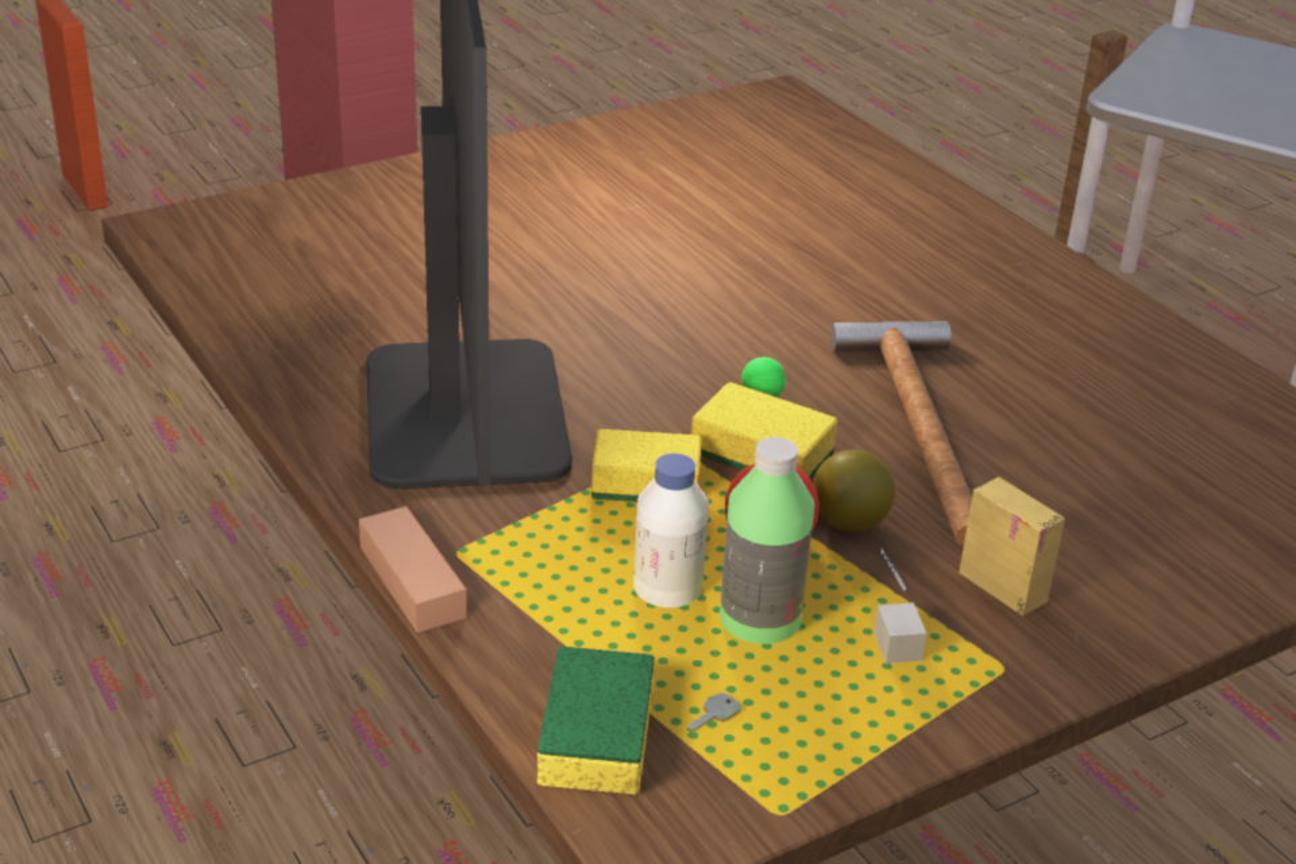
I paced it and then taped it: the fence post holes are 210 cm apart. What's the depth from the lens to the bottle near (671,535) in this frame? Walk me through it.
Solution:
Physical size ≈ 12.1 cm
Edge pixels: (667, 607), (676, 454)
Size in the image = √((676 − 667)² + (607 − 454)²) = 153 px
Focal length ≈ 1800 px
Depth = focal length × physical size / size in the image = 1800 × 12.1 / 153 = 142.4 cm
